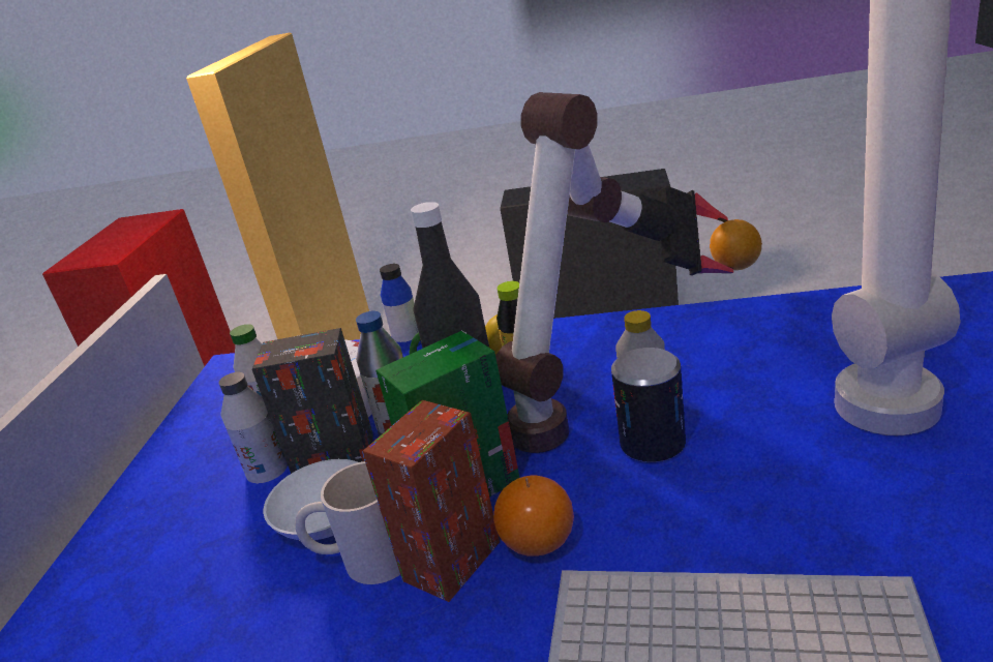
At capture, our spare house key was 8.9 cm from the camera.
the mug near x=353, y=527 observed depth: 74.5 cm
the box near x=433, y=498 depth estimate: 69.9 cm
